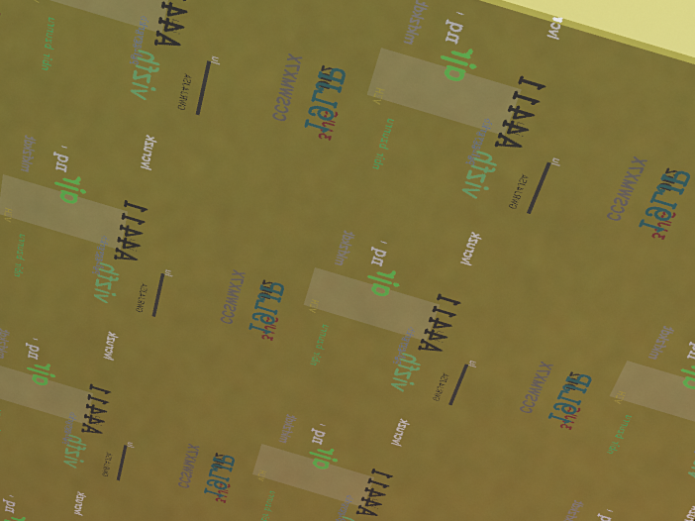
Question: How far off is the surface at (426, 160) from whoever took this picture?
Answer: Around 16.5 in

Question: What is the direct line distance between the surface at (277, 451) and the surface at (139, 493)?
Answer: Around 1.7 in

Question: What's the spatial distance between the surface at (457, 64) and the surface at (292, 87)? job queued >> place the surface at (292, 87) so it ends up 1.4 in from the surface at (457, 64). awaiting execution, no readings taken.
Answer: Around 1.3 in

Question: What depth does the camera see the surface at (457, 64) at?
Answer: Around 15.7 in

